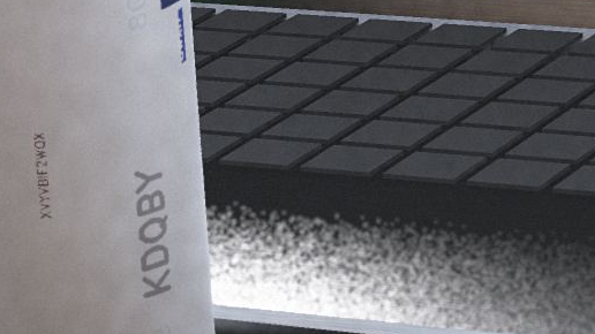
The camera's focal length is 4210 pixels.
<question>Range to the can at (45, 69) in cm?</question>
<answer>72.1 cm</answer>
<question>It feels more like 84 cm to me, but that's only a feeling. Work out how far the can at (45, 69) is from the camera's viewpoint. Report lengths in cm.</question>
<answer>72.1 cm</answer>
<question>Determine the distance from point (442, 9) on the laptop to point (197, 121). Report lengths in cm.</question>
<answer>24 cm</answer>
